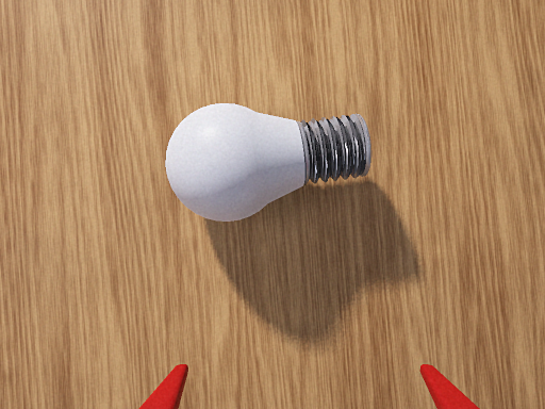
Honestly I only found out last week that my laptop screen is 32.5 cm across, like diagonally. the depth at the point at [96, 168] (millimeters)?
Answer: ~196 mm
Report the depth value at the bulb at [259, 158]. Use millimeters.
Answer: ~160 mm
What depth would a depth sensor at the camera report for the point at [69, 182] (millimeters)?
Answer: ~195 mm
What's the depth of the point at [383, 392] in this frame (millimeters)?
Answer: ~203 mm
